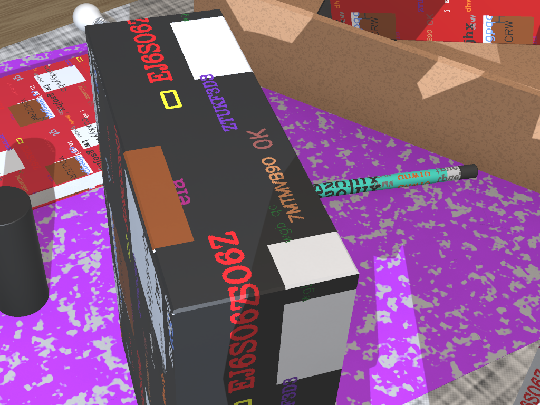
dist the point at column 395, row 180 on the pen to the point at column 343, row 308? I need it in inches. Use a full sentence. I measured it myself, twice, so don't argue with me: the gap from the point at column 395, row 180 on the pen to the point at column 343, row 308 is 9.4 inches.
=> Measured point to point, the point at column 395, row 180 on the pen and the point at column 343, row 308 are 9.4 inches apart.
